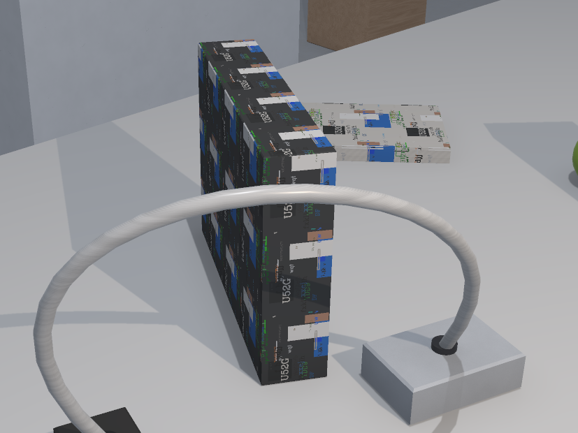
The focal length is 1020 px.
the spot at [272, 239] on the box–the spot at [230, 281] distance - 16 cm.
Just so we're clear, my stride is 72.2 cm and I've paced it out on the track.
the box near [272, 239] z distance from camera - 74.1 cm.
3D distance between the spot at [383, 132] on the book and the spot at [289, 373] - 48.3 cm.
